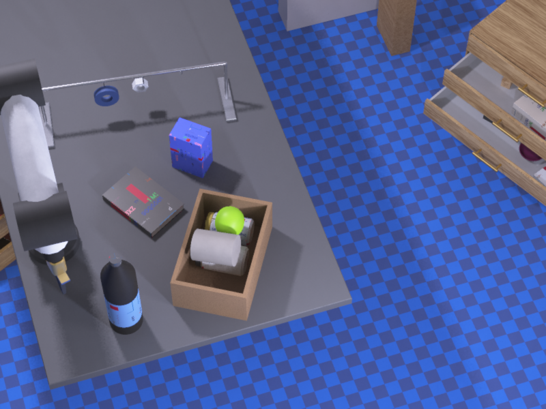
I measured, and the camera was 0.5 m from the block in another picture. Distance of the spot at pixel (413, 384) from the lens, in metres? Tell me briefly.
The z-distance from the camera to the spot at pixel (413, 384) is 4.46m.
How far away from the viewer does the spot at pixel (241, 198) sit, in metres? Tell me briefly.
The camera sees the spot at pixel (241, 198) at a depth of 3.64m.
